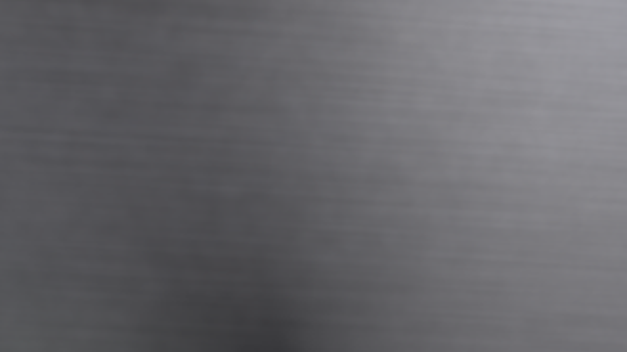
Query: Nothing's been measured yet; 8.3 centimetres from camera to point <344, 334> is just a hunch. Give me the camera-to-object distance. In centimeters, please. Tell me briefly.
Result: Depth: 9.3 centimetres.
